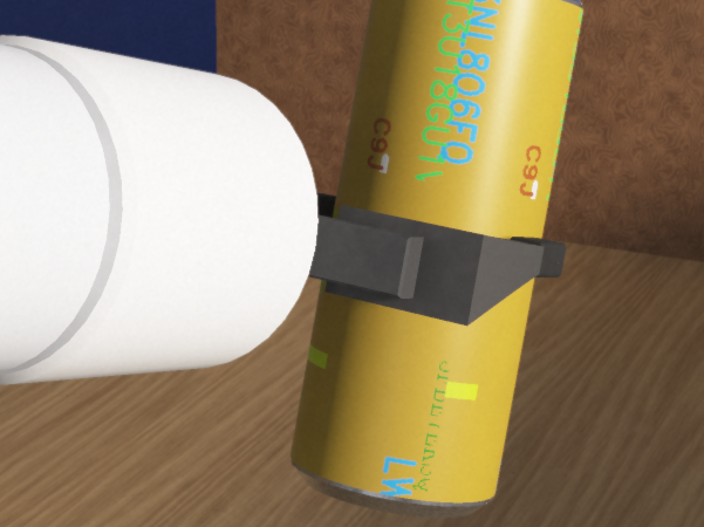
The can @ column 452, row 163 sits 38.5 cm from the camera.
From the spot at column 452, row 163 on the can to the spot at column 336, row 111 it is 128.5 cm.
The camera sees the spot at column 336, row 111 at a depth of 166.2 cm.
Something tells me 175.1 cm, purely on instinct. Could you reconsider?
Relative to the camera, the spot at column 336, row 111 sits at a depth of 166.2 cm.
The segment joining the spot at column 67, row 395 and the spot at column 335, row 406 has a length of 87 cm.
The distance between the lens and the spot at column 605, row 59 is 152.8 cm.
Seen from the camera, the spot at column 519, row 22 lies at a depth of 38.4 cm.
